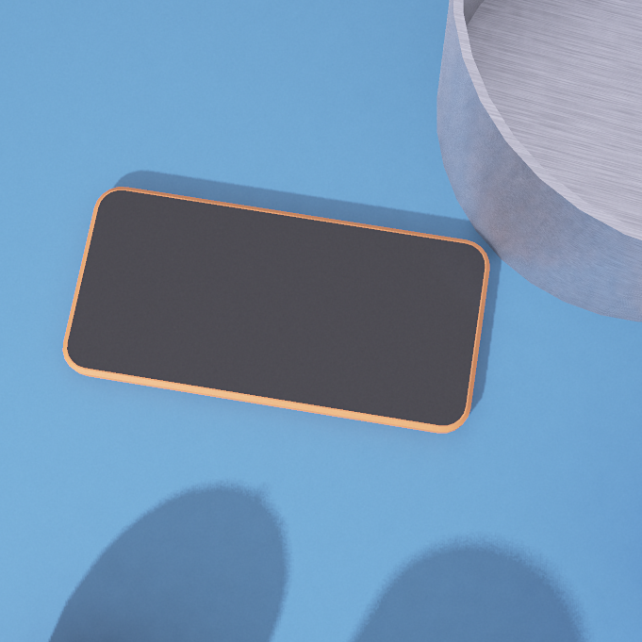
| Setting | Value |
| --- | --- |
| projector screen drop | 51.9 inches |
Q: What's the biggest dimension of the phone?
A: 5.9 inches
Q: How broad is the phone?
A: 2.8 inches
